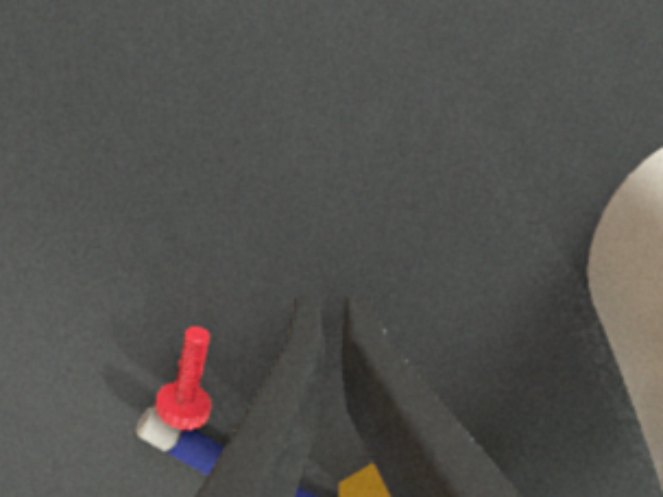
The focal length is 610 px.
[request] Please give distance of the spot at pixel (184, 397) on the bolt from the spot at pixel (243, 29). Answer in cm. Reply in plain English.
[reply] Approximately 9.3cm.
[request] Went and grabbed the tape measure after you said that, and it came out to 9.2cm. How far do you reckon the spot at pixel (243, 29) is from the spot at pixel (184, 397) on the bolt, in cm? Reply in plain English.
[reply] 9.2cm
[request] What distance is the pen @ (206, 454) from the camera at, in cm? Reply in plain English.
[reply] It's 16.4cm away.
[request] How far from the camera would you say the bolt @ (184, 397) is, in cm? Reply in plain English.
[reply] The camera is 15.2cm from the bolt @ (184, 397).
